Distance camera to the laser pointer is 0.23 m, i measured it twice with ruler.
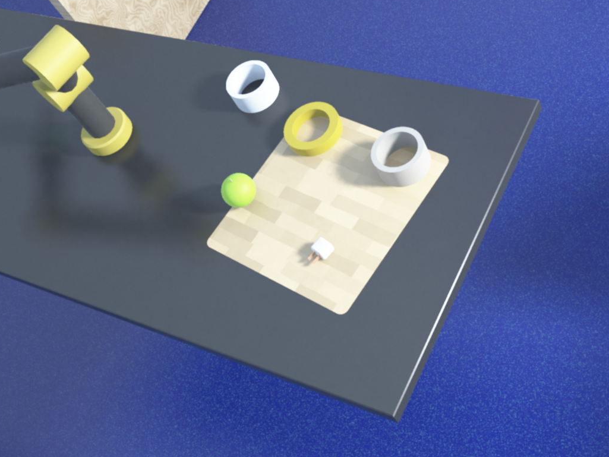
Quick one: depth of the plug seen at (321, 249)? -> 1.77 m.
